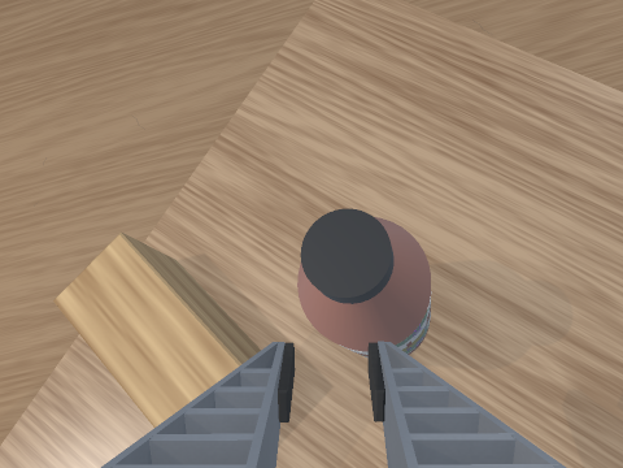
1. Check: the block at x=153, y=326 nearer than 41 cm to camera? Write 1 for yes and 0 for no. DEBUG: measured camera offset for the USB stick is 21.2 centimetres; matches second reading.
1.
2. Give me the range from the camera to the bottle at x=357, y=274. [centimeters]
Approximately 17.1 cm.
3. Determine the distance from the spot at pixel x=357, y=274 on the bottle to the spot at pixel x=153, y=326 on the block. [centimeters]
Approximately 14.8 cm.
